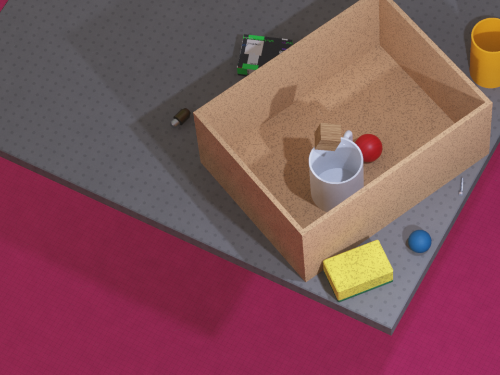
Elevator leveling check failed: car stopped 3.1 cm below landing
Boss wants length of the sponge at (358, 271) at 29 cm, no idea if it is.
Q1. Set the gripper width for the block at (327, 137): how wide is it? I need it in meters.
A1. around 0.04 metres

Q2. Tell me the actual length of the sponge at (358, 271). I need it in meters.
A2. around 0.11 metres

